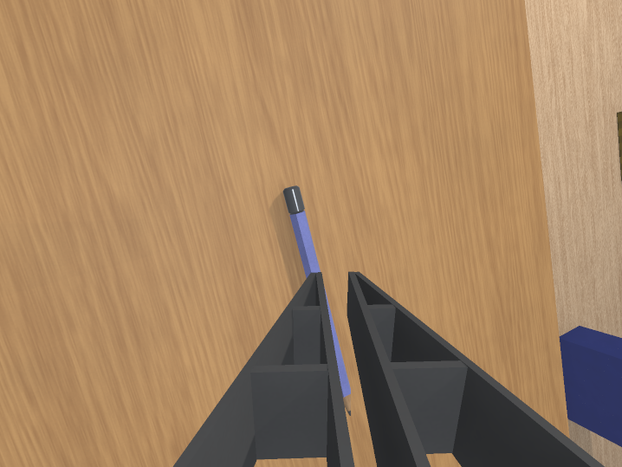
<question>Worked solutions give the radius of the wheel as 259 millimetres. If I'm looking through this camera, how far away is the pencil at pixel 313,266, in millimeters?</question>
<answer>173</answer>
